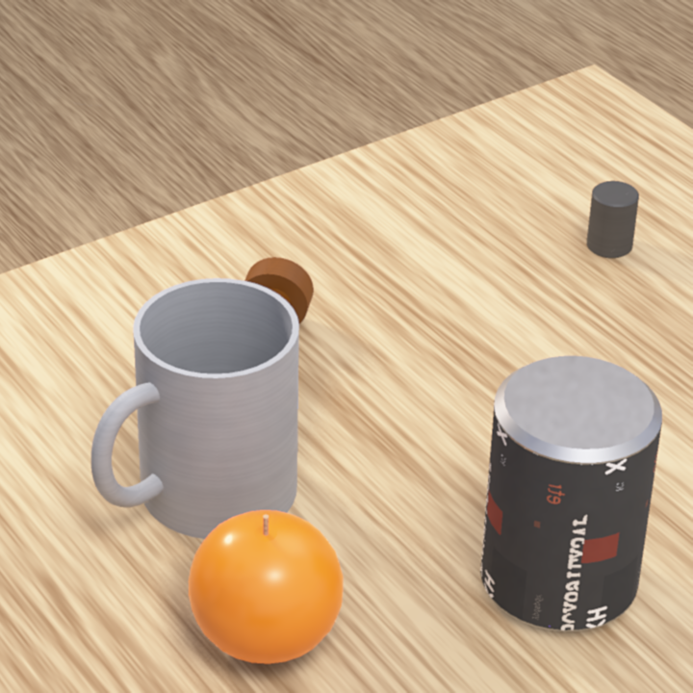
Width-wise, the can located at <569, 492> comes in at 7.2 centimetres.
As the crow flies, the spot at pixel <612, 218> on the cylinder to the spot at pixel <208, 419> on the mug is 32.7 centimetres.
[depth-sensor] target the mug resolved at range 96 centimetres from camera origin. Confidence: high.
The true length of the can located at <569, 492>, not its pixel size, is 12.1 centimetres.
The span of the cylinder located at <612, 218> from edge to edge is 2.5 centimetres.
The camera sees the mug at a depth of 96 centimetres.
